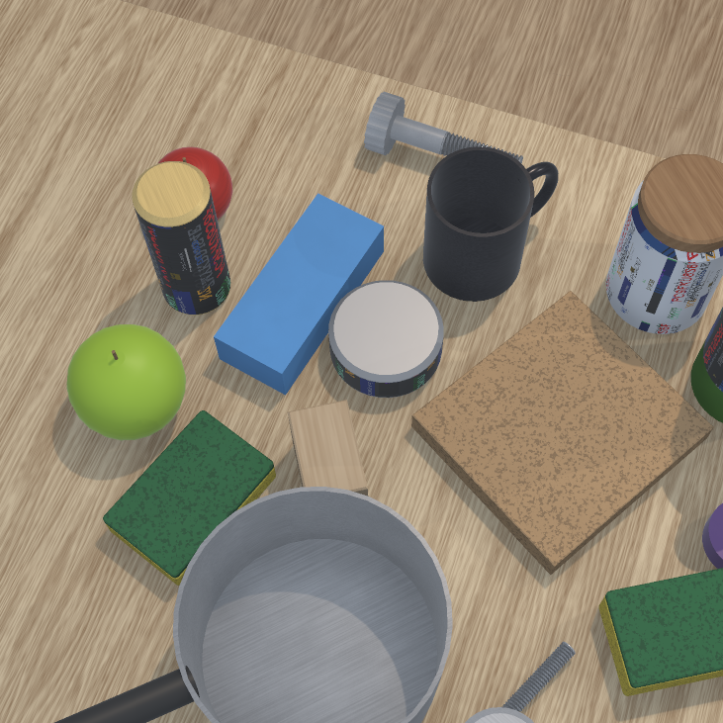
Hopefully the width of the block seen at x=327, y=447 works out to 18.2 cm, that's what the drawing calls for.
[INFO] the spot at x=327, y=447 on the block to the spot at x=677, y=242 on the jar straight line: 27.2 cm.
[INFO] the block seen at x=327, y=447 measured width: 4.1 cm.
